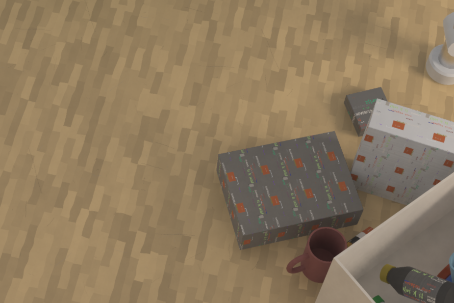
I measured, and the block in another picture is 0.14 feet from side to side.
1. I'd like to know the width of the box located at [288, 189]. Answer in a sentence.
I'd estimate 0.7 feet.
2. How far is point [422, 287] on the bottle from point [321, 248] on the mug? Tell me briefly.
Approximately 0.8 feet.
